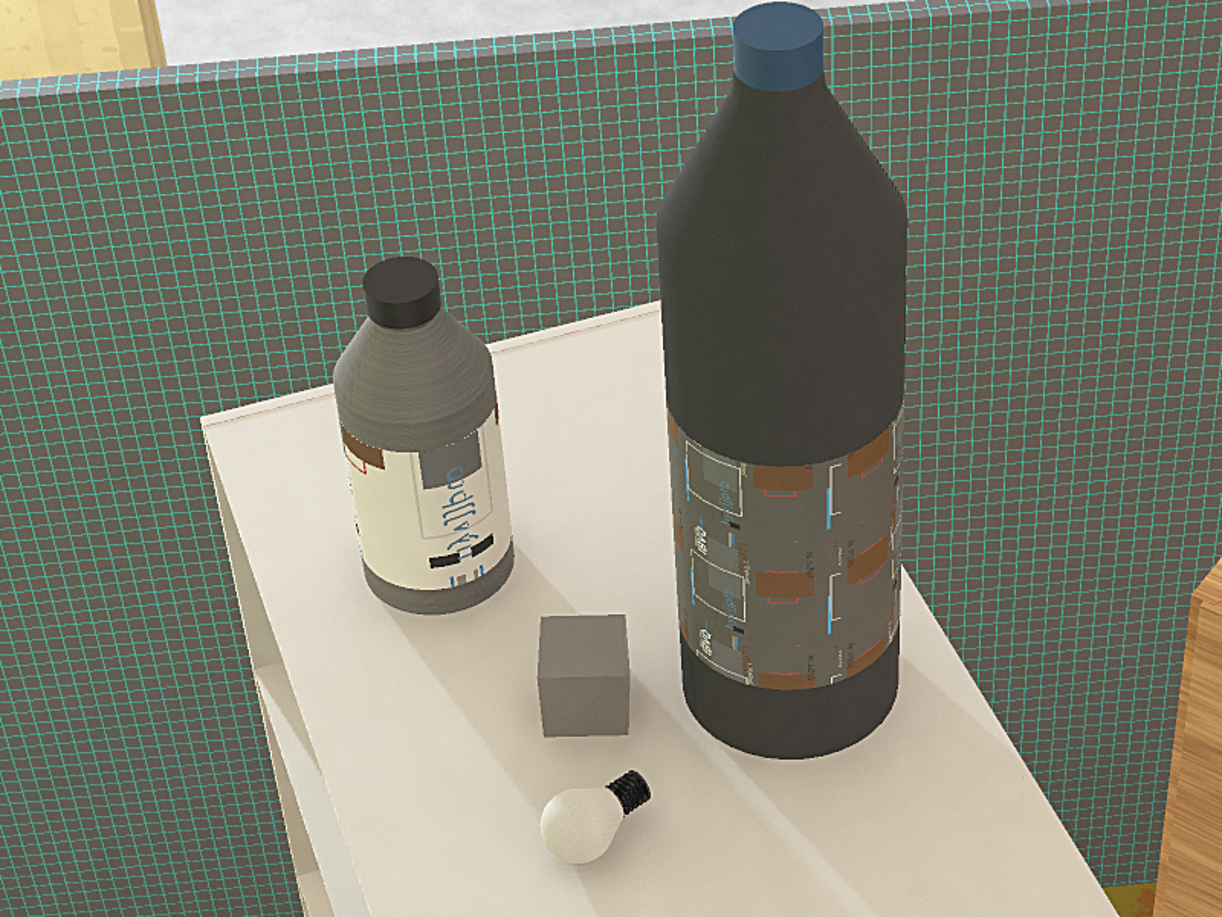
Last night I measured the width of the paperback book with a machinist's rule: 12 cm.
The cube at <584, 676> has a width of 3.5 cm.
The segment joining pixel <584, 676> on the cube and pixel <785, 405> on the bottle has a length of 17 cm.
